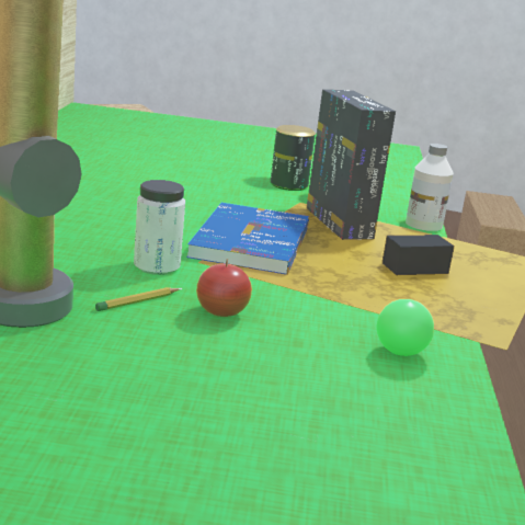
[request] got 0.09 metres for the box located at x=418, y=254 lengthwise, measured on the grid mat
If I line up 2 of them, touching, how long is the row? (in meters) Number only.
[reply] 0.18
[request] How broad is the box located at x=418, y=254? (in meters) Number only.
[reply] 0.05
